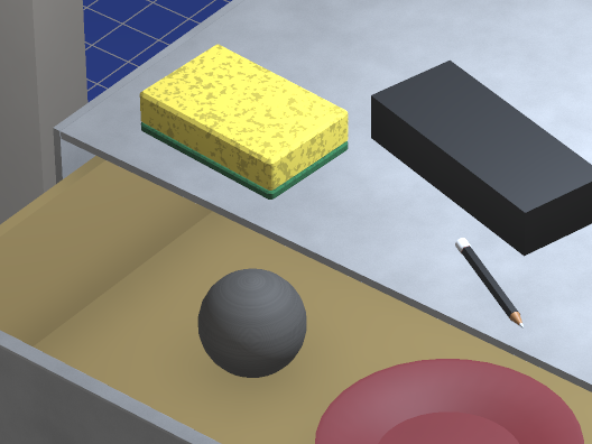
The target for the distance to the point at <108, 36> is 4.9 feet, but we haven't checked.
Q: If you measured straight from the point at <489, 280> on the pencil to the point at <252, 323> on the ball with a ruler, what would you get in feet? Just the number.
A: 0.6
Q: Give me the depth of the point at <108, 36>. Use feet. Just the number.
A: 16.7
